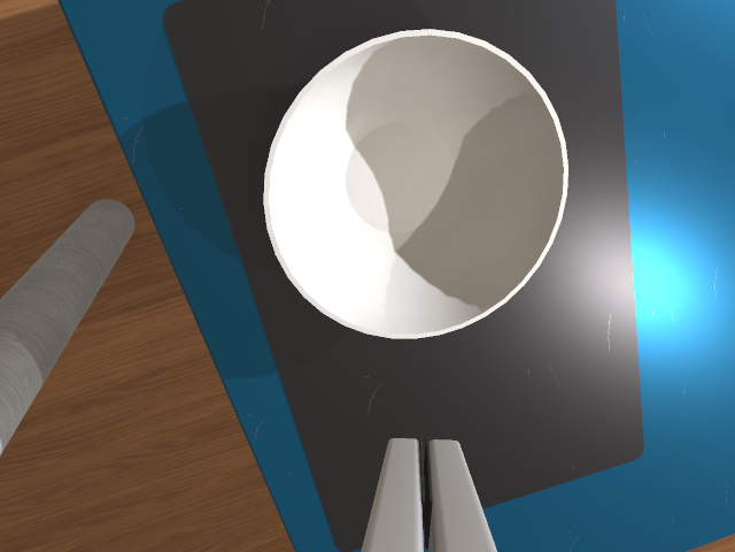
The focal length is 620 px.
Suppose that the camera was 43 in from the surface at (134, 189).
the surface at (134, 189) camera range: 43 in
